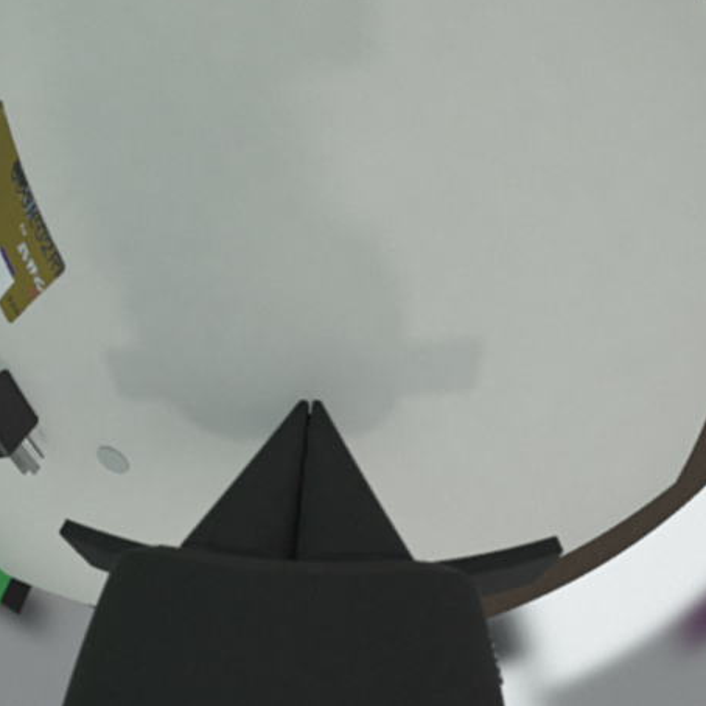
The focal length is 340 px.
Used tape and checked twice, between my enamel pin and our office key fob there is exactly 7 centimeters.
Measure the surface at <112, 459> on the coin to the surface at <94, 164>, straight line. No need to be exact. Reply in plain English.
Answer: Looks like 13 centimeters.
